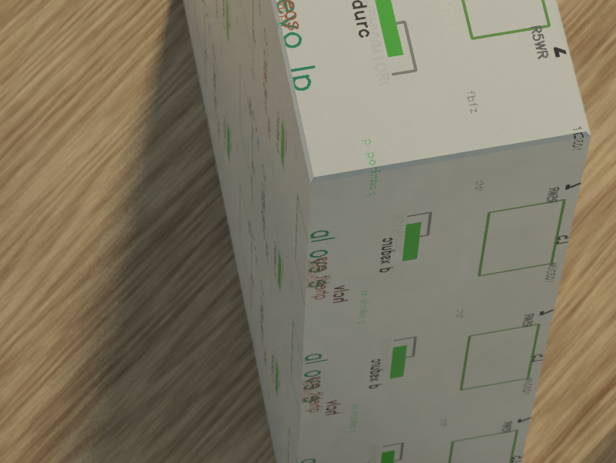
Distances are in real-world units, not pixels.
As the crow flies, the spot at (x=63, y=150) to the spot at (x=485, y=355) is 18 cm.
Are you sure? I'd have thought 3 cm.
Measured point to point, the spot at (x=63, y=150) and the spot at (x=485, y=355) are 18 cm apart.
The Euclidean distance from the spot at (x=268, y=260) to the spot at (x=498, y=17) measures 13 cm.
